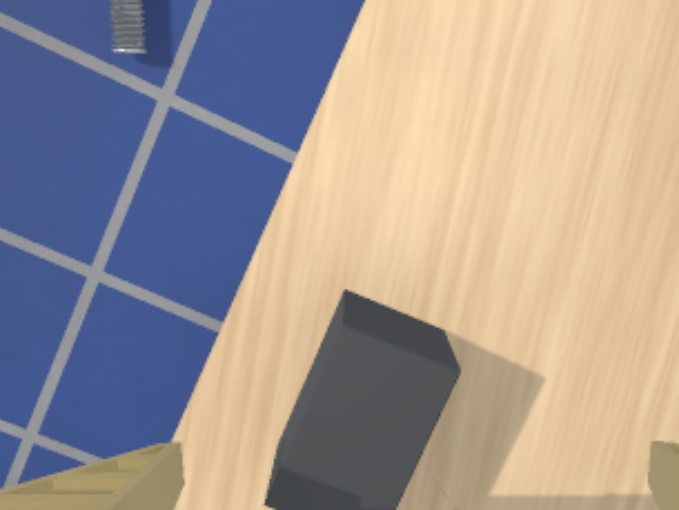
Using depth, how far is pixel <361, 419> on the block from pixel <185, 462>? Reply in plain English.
Around 6.7 cm, point to point.

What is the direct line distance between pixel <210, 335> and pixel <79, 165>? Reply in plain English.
About 5.4 cm, straight-line.

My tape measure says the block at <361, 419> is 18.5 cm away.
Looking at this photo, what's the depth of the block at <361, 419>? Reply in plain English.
That's given as 18.5 cm.

